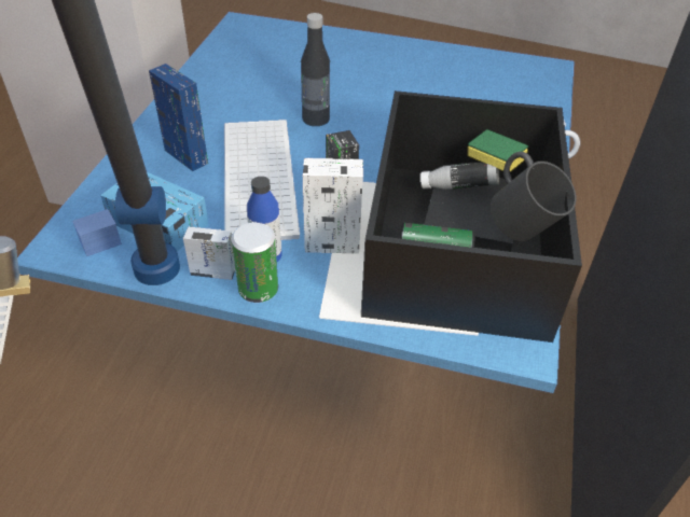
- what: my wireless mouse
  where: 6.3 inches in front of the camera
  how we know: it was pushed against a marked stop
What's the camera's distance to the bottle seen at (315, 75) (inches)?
Approximately 54.3 inches
